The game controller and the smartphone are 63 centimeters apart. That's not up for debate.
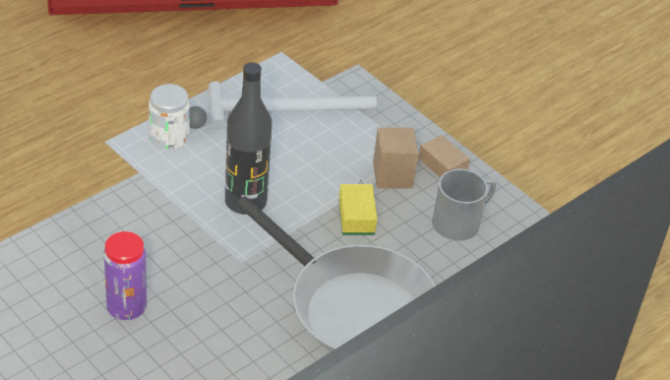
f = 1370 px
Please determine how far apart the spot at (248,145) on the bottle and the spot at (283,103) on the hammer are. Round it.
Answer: 32 centimeters.
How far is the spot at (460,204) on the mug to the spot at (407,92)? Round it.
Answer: 161 centimeters.
